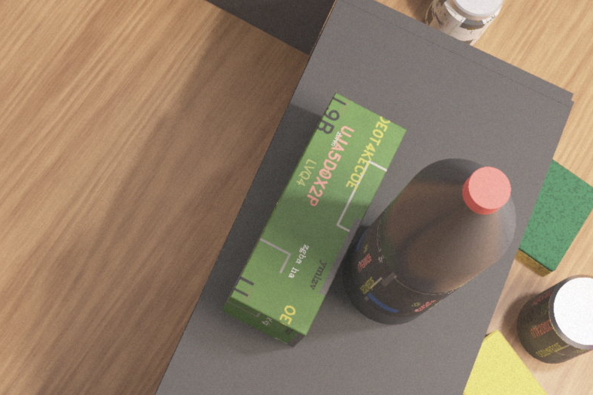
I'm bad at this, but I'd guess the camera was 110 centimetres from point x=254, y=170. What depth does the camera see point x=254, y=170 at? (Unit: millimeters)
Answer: Its depth is about 1440 mm.
